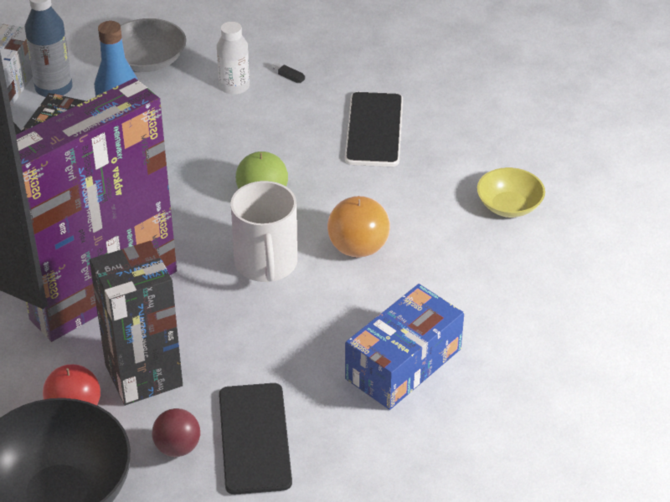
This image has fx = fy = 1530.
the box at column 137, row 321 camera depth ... 1.77 meters
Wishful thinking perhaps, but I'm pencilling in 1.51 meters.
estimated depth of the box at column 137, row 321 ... 1.77 meters
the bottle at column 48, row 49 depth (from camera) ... 2.22 meters
